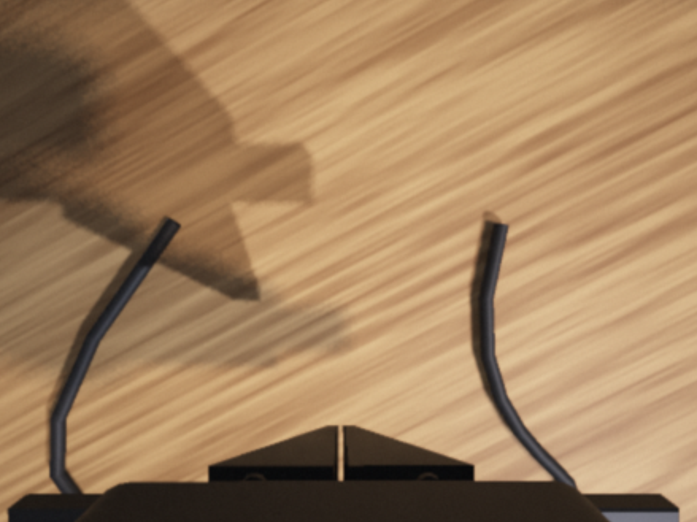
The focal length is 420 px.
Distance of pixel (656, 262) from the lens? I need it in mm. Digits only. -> 177
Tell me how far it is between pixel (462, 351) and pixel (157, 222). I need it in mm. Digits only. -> 140
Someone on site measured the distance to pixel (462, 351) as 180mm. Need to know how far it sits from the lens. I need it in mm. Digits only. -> 180
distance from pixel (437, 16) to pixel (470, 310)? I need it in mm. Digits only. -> 121
